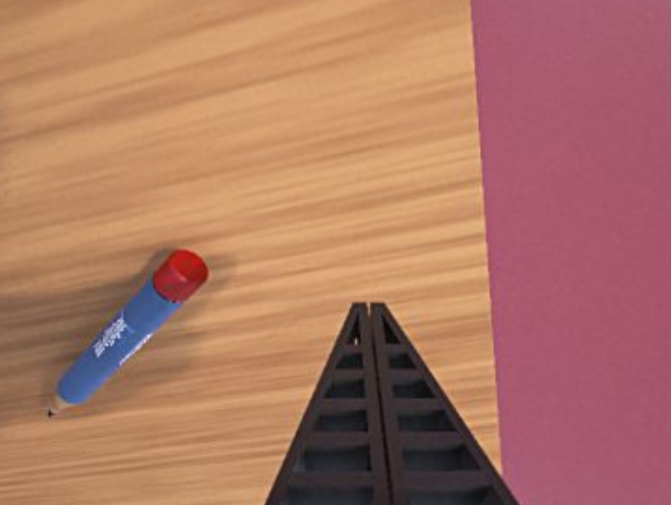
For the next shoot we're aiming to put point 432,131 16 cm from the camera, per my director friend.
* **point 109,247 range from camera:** 17 cm
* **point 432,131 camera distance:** 14 cm
